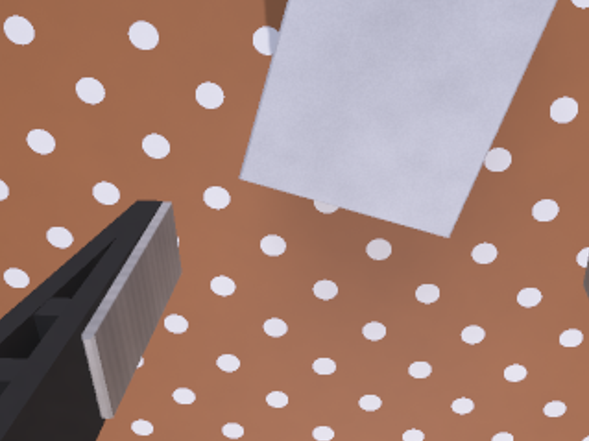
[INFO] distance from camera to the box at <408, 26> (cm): 18.6
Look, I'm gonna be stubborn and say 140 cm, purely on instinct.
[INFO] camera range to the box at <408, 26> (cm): 18.6
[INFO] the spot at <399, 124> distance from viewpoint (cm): 20.4
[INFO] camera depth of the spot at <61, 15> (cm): 29
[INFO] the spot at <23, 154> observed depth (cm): 33.2
